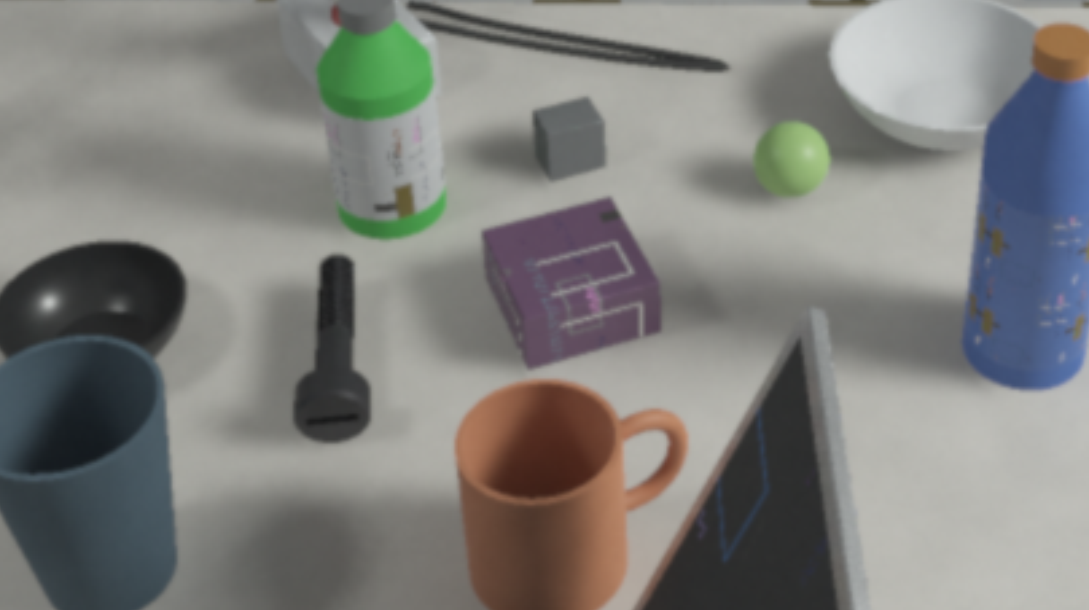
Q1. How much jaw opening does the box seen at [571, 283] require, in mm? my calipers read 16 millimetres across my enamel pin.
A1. 81 millimetres.

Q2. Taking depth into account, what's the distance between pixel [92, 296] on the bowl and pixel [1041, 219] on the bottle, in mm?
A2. 510 millimetres.

